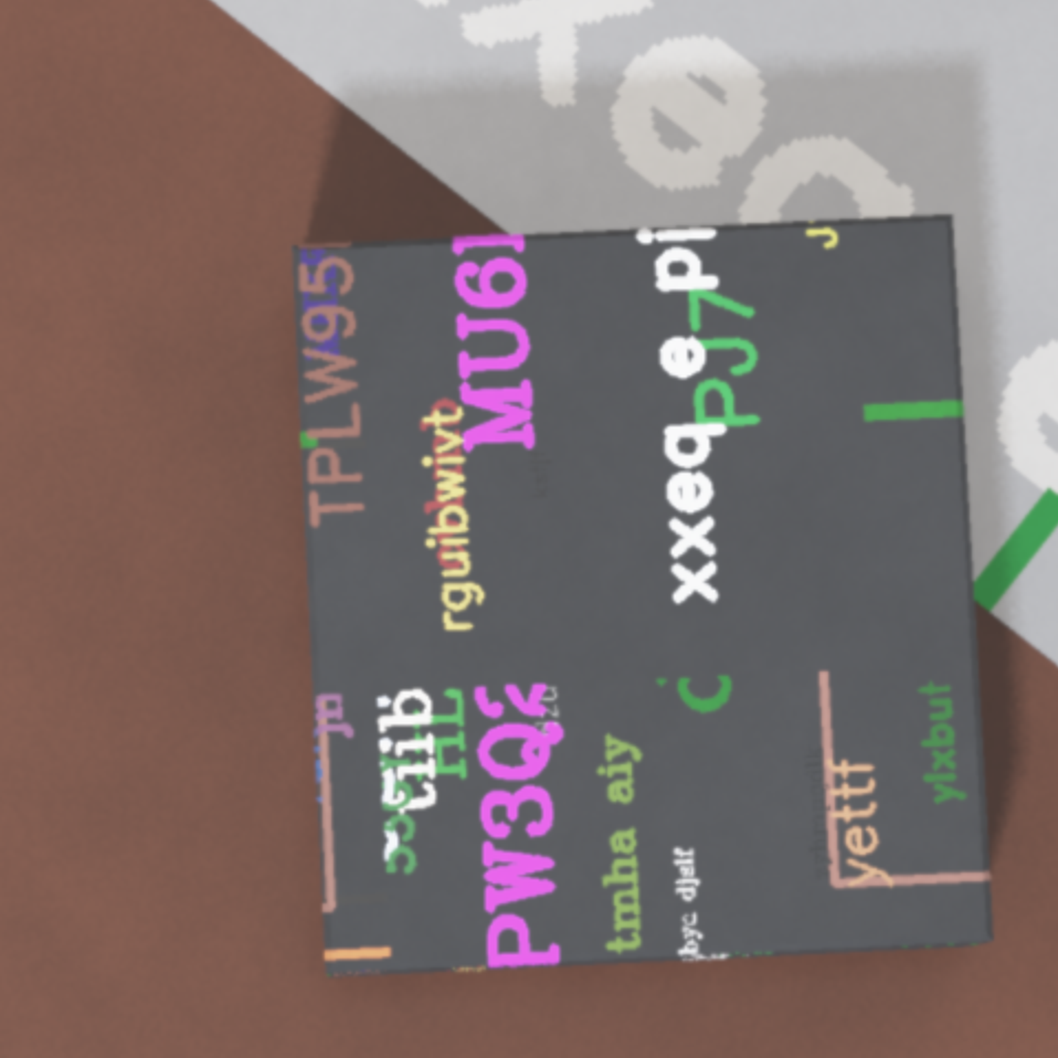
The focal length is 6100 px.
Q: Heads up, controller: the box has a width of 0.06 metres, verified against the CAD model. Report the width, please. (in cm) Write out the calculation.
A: Actual span ≈ 6.0 cm, as given
There's nothing to calculate: the width is 6.0 cm.
